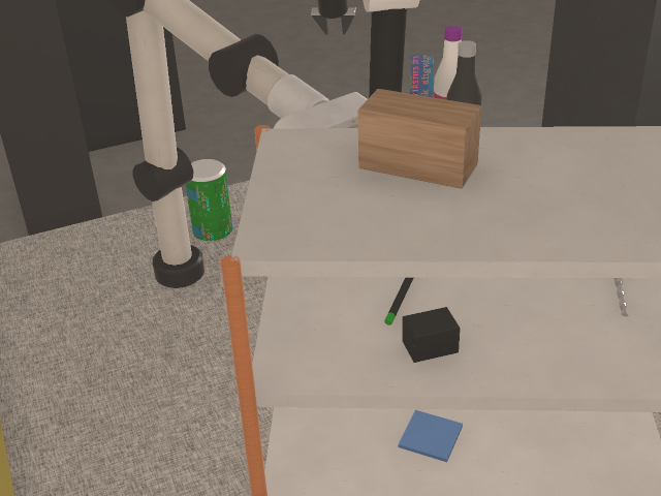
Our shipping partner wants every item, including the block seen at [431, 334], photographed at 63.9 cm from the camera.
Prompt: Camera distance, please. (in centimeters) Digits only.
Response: 77.5

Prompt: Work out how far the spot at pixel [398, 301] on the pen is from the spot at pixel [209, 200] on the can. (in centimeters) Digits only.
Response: 63.6

